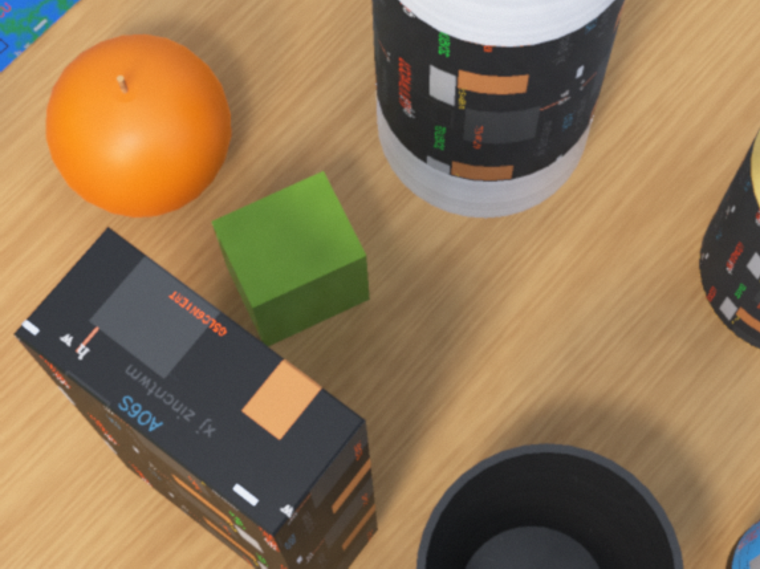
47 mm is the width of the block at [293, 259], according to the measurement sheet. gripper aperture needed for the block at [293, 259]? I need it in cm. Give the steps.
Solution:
Physical size ≈ 4.7 cm (given)
No estimate is needed, so the answer is 4.7 cm.
